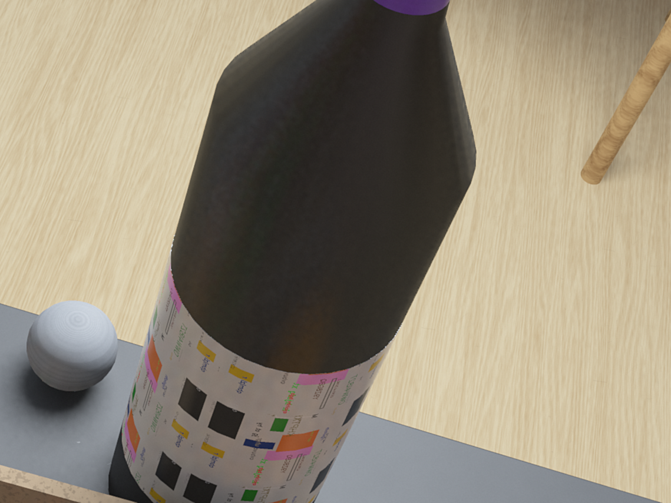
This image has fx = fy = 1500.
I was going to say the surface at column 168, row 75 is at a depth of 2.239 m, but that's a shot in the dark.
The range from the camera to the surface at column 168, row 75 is 1.825 m.
